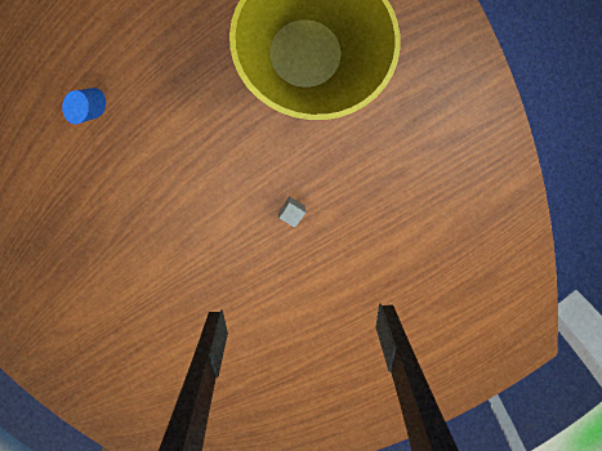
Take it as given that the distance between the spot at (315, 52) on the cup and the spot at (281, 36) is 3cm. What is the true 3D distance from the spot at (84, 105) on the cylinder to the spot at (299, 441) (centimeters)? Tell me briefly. It comes to 59.7cm.
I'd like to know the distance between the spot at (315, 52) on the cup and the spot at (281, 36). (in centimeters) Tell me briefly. 3cm, as you mentioned.
